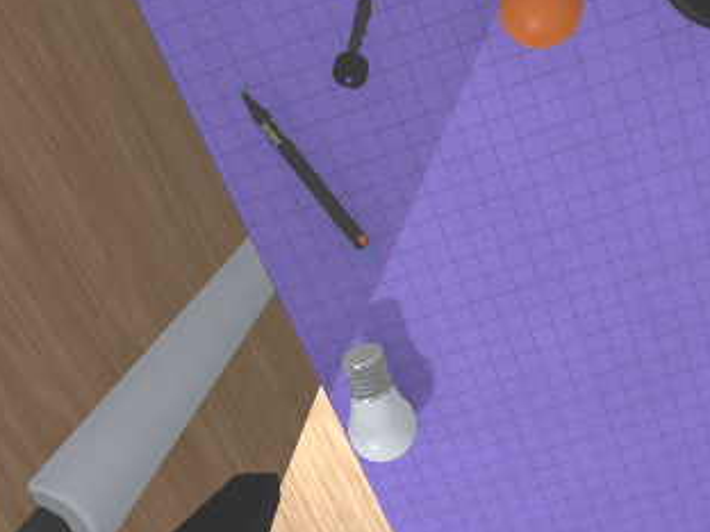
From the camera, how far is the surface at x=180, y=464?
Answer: Its depth is about 657 millimetres.
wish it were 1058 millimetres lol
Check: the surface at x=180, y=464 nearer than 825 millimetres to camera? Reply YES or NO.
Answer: YES.
